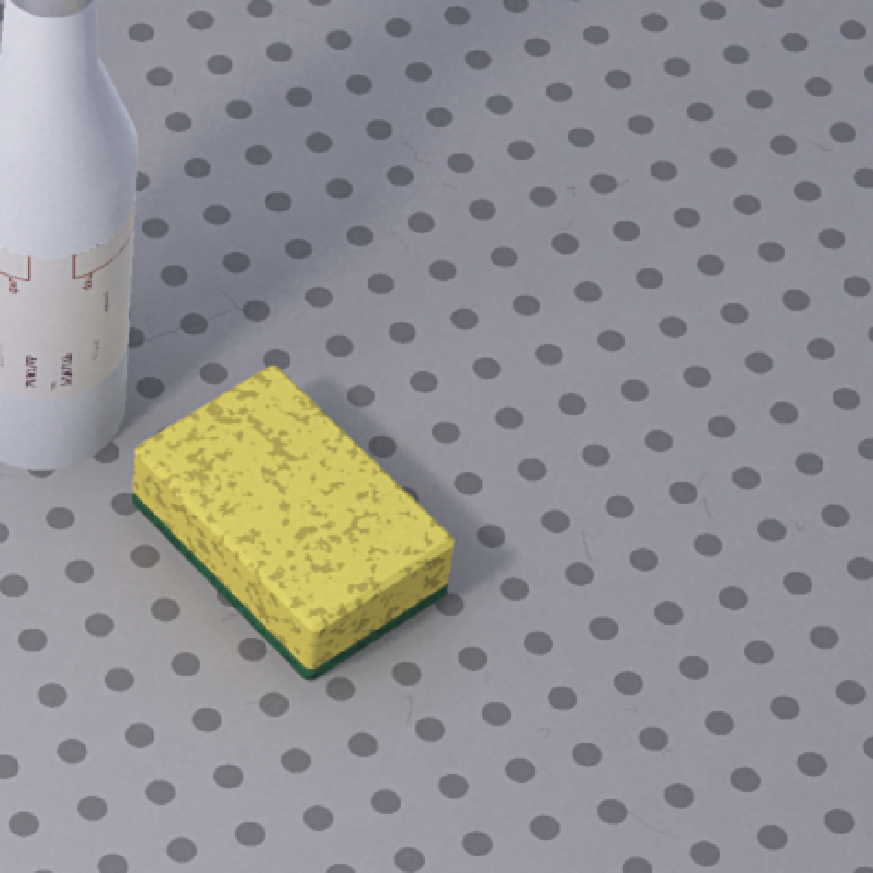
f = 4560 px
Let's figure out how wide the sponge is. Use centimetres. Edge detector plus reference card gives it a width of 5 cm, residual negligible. 5 cm
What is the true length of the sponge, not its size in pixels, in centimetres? 7 cm
